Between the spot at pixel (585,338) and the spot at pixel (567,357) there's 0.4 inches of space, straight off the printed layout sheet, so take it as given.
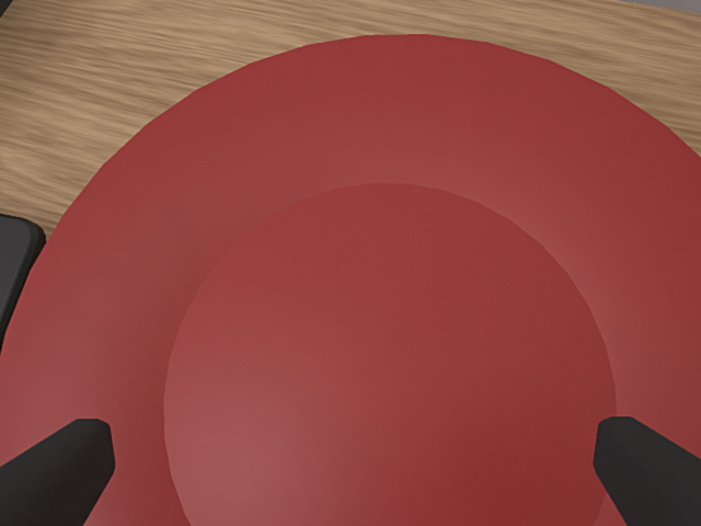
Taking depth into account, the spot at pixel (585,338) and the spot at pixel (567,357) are 0.4 inches apart.
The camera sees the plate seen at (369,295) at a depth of 8.5 inches.
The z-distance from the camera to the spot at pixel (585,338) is 8 inches.
